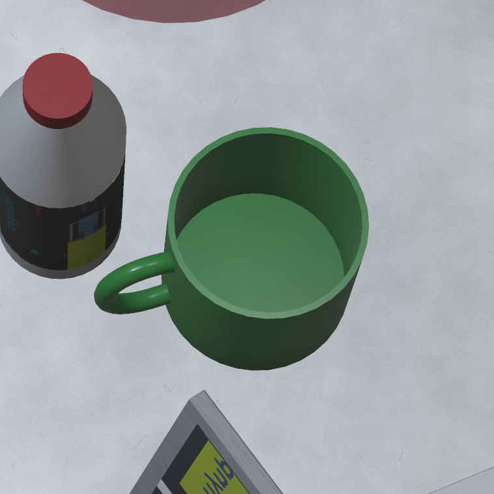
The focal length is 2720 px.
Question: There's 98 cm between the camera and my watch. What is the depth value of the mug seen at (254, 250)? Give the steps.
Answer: Real size ≈ 9.1 cm
Edges: (169, 207), (351, 288)
Size in pixels = √((351 - 169)² + (288 - 207)²) = 199 px
Depth = focal length · real size / size in pixels = 2720 · 9.1 / 199 = 124.4 cm
